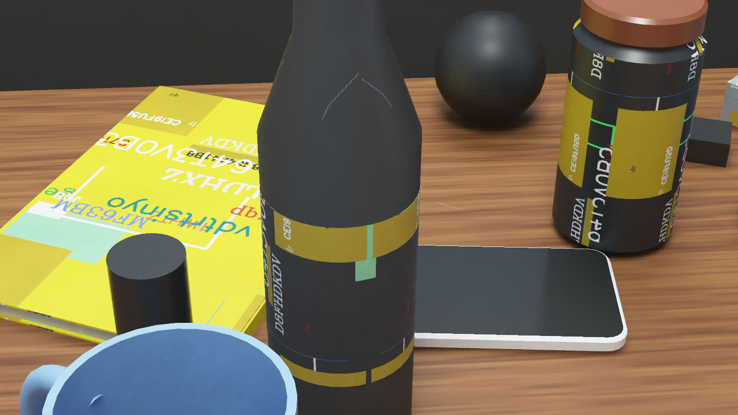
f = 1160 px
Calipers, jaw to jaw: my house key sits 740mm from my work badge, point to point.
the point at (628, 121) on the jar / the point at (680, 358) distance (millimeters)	112
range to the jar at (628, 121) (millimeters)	542
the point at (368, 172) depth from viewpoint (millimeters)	397
